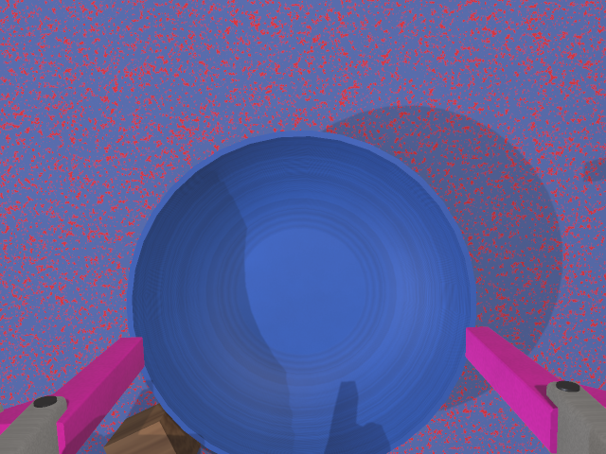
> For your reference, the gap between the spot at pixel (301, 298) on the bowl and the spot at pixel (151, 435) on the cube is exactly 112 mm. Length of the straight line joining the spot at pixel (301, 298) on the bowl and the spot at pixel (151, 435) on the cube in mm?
112 mm
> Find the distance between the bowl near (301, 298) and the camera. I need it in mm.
300 mm
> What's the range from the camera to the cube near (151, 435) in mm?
274 mm
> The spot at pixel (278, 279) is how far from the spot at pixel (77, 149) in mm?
143 mm
